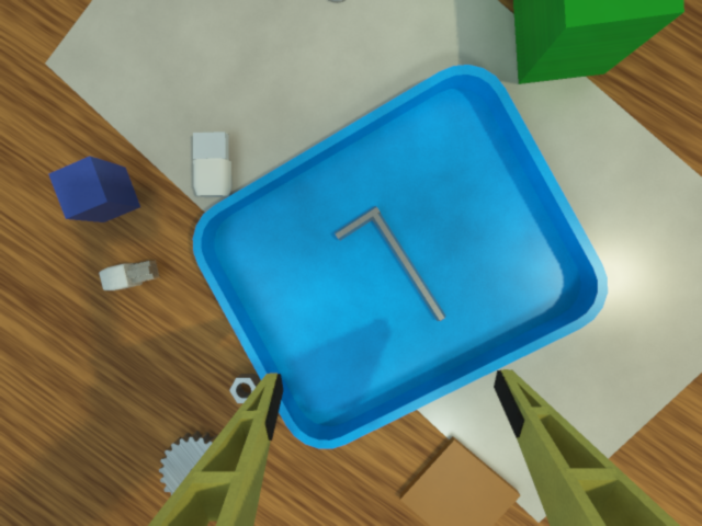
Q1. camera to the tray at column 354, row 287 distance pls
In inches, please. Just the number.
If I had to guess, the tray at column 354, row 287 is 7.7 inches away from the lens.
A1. 8.5

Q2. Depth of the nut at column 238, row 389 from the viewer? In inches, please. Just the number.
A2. 8.9

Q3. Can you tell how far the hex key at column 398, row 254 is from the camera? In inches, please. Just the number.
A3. 8.2

